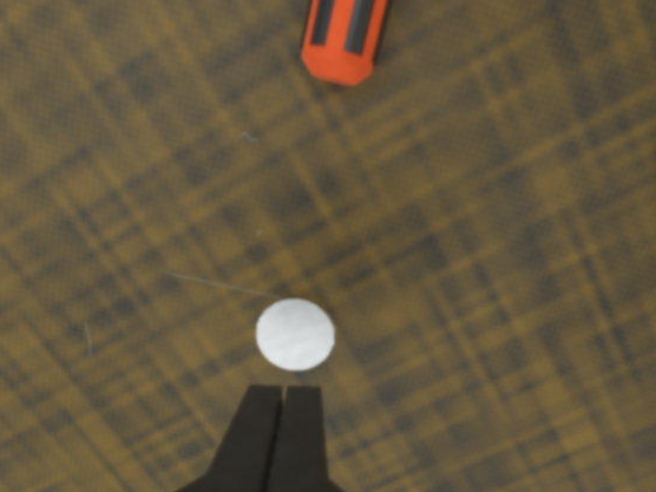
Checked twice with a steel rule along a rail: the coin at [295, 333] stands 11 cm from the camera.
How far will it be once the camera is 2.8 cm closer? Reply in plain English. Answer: That would be 8.2 cm.
